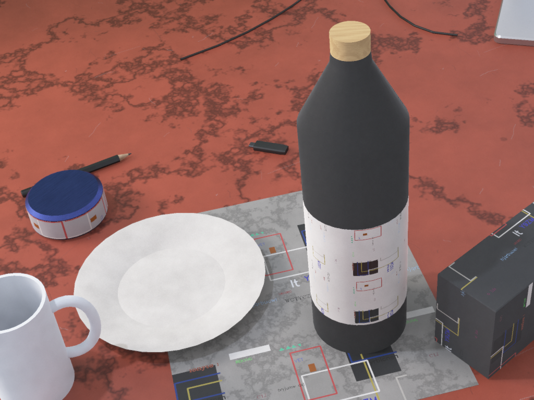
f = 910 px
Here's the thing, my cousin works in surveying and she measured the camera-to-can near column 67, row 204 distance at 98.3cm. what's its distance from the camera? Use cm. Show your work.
Distance = 98.3 cm (your figure)
Answer: 98.3 cm
